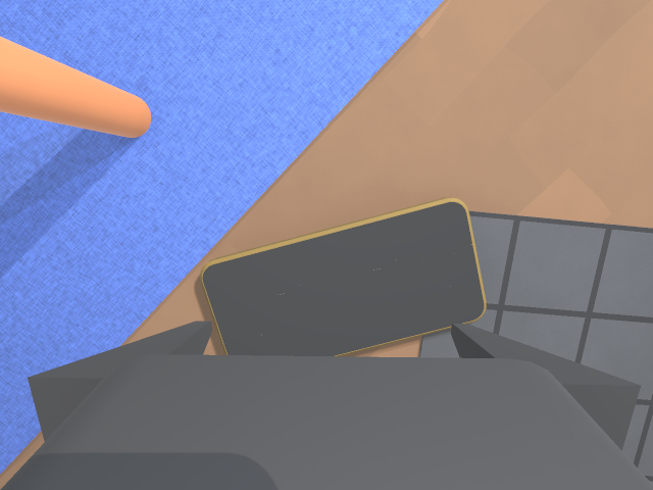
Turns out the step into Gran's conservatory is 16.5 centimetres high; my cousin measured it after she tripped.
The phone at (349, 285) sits 19.7 centimetres from the camera.
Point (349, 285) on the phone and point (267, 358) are 12.2 centimetres apart.
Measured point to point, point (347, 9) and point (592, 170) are 73.6 centimetres apart.
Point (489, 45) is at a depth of 18.7 centimetres.
